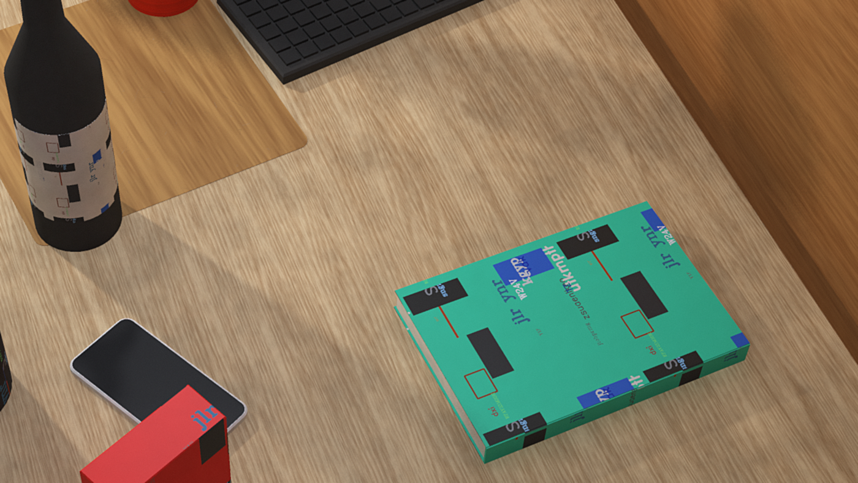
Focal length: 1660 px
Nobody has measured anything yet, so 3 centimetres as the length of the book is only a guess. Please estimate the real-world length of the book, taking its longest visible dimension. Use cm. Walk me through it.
Depth ~ 139.6 cm
Edges: (435, 378), (699, 273)
Size in pixels = sqrt((699 - 435)**2 + (378 - 273)**2) = 284 px
Physical size = depth * size in pixels / focal length = 139.6 * 284 / 1660 = 23.9 cm
